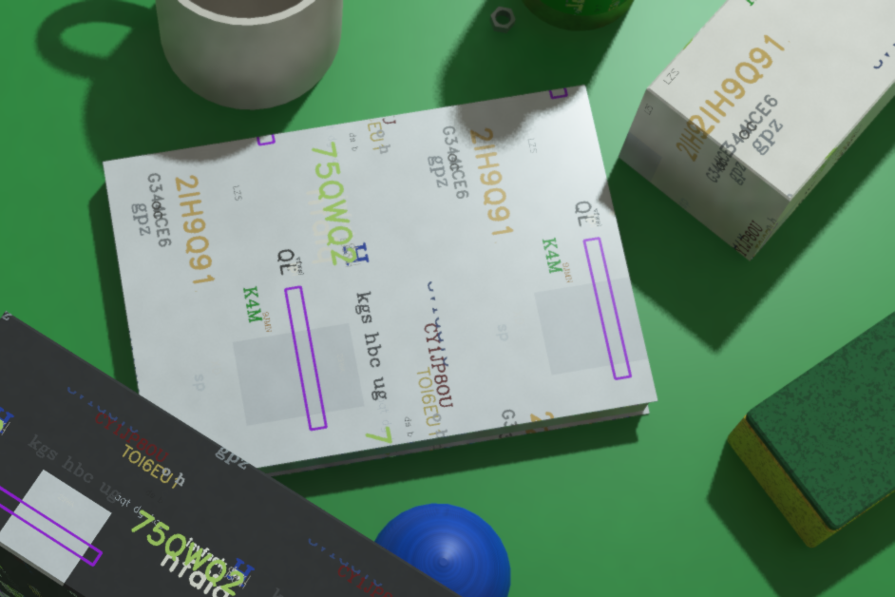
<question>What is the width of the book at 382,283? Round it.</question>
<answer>0.14 meters</answer>
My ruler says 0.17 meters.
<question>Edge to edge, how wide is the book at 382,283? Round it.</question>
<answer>0.17 meters</answer>
